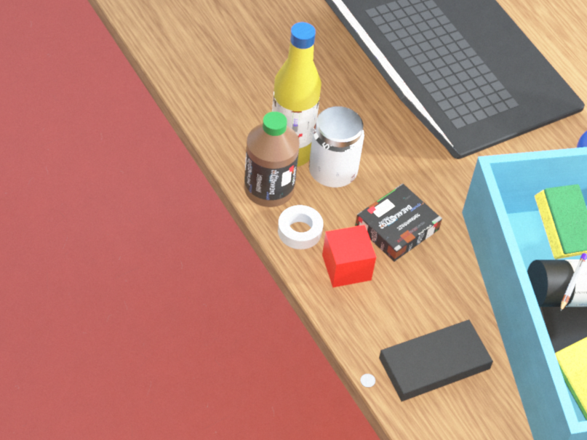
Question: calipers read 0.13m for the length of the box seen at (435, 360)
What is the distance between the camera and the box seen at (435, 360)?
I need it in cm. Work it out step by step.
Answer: True size = 13.0 cm (given)
Edges: (389, 376), (481, 342)
Size in the image = sqrt((481 - 389)**2 + (376 - 342)**2) = 98 px
Focal length ~ 1210 px
Depth = focal length * true size / size in the image = 1210 * 13.0 / 98 = 160.5 cm
